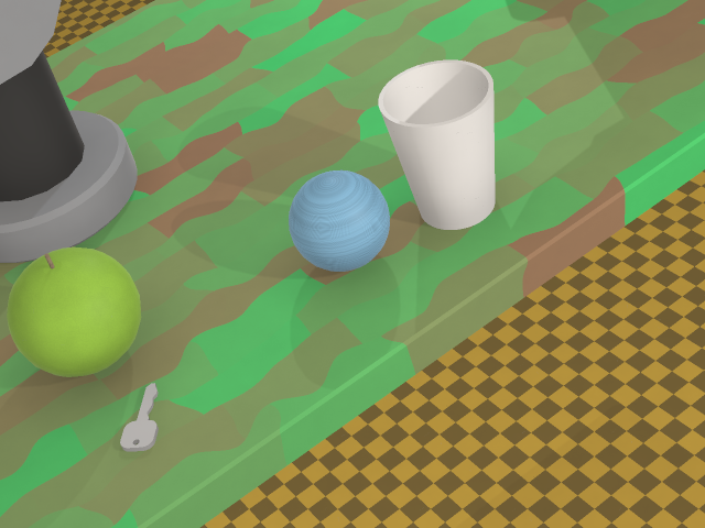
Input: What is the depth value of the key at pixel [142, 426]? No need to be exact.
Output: 70 cm
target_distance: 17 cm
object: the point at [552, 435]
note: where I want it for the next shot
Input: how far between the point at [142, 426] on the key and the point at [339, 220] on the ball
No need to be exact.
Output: 17 cm
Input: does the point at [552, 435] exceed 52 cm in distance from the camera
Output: yes
